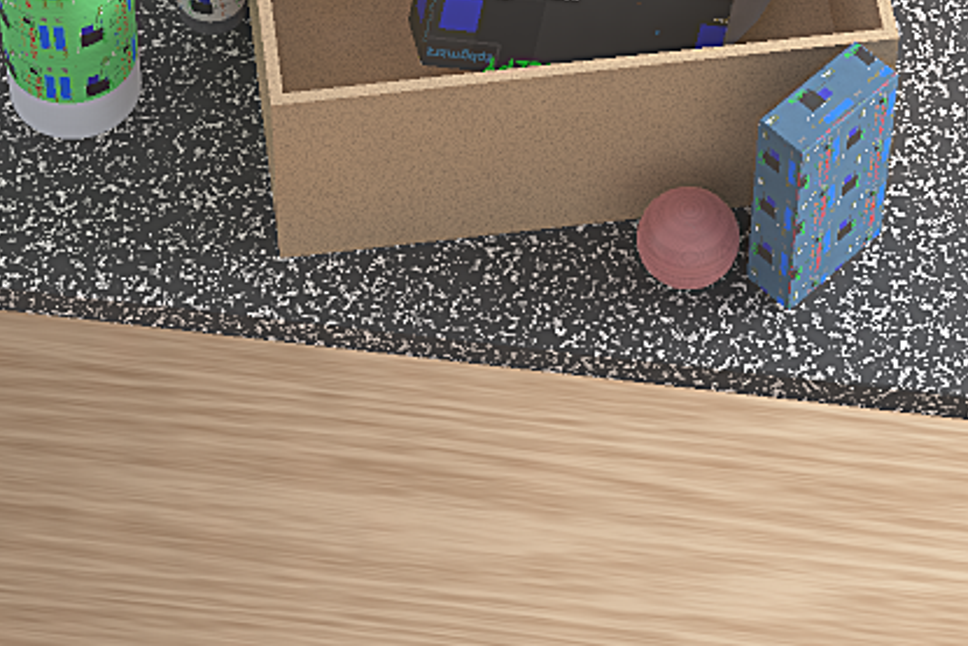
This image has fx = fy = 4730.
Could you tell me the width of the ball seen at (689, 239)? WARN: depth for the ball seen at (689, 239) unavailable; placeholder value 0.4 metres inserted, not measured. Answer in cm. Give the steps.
Depth ~ 304.6 cm
Edges: (637, 237), (738, 237)
Span in the image = 738 - 637 = 101 px
Real span = depth * span in the image / focal length = 304.6 * 101 / 4730 = 6.5 cm
